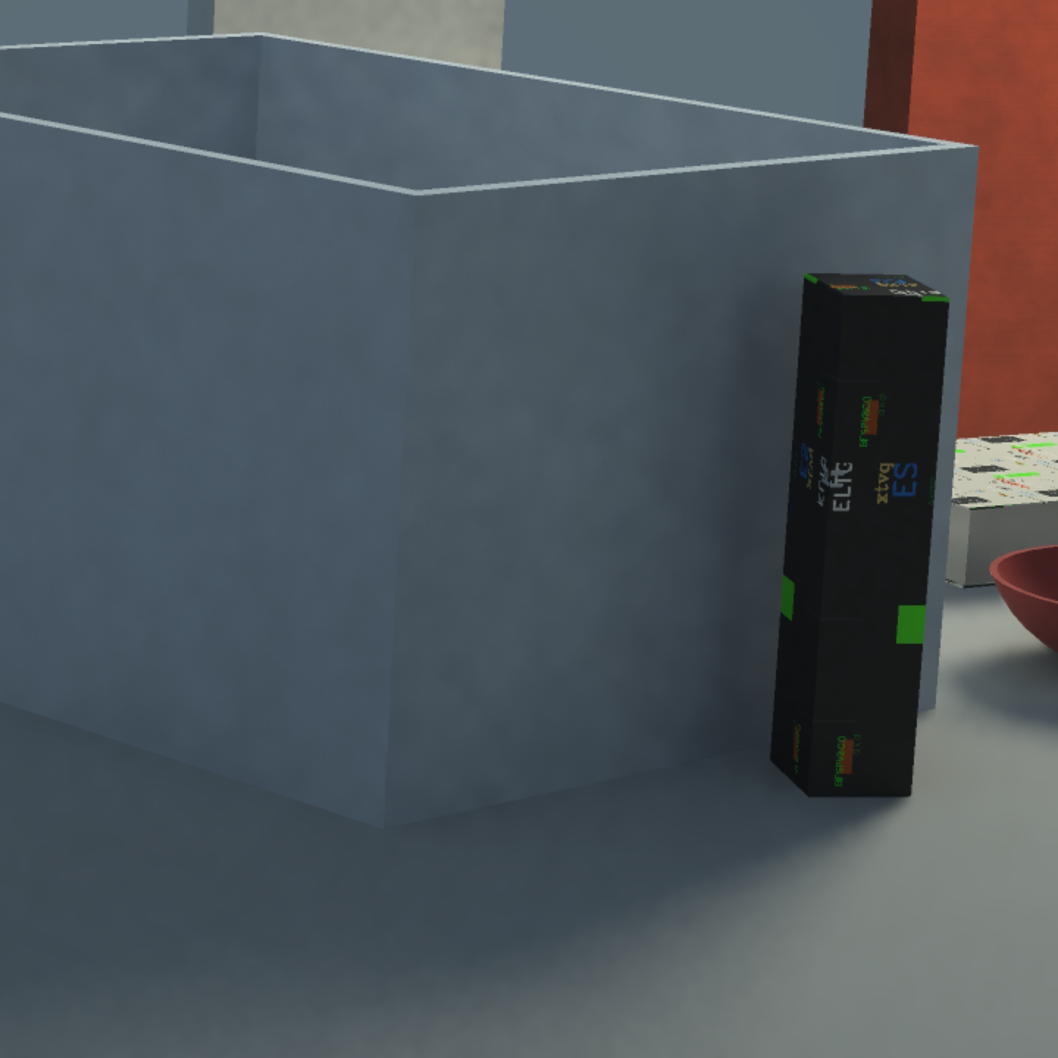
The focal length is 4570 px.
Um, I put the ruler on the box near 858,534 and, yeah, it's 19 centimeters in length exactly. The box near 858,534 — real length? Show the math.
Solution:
True size = 19.0 cm (your figure)
So the length is 19.0 cm.
